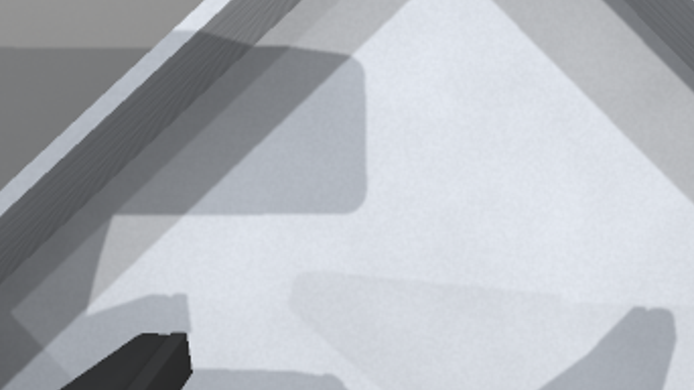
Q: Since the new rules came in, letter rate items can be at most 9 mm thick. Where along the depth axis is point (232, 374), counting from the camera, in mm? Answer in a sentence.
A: That's 120 mm.
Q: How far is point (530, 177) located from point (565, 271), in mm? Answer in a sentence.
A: I'd say 18 mm.
